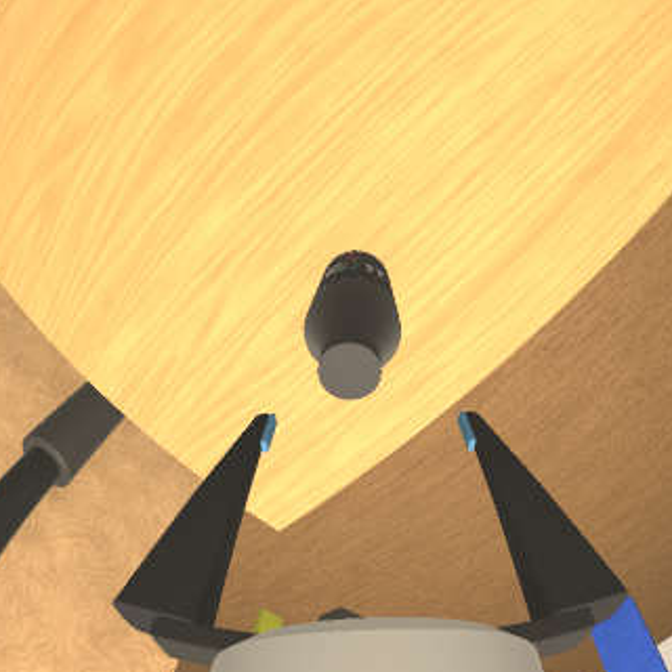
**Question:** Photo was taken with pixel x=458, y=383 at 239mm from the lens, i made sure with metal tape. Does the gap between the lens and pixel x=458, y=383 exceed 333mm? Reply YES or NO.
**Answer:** NO.

